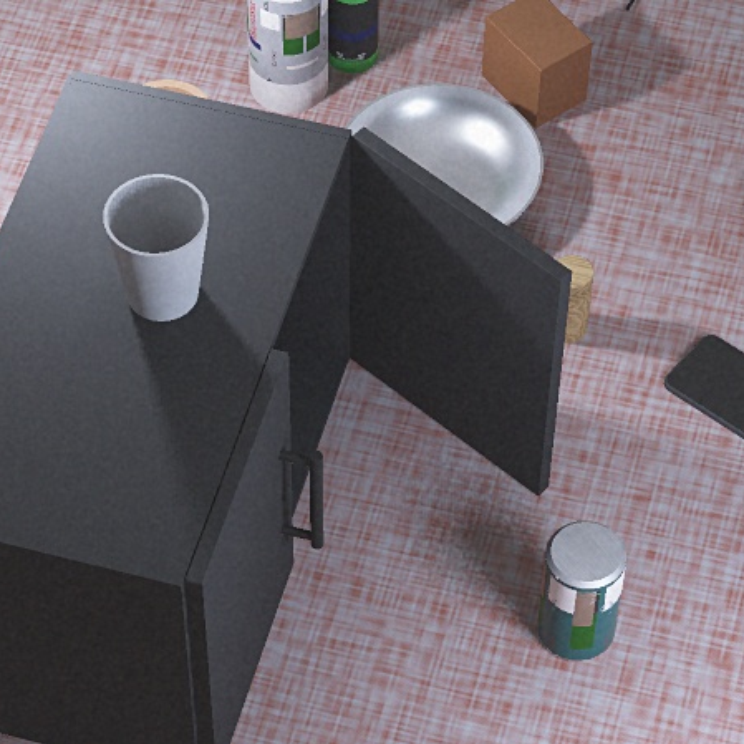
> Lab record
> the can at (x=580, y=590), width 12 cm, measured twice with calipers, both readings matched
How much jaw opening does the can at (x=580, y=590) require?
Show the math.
Actual size = 12.0 cm (as stated)
So the width is 12.0 cm.
